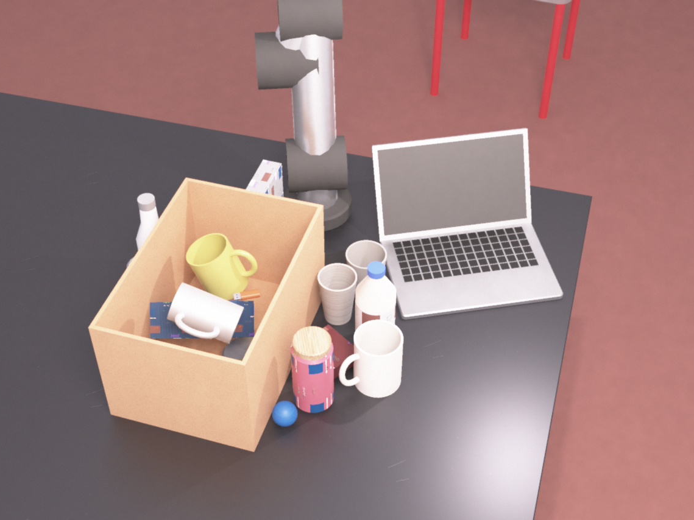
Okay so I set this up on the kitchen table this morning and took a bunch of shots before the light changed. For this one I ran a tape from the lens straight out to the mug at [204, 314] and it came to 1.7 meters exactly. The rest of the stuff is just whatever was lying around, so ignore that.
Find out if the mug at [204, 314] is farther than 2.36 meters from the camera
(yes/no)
No.
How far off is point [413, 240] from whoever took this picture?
2.07 meters.
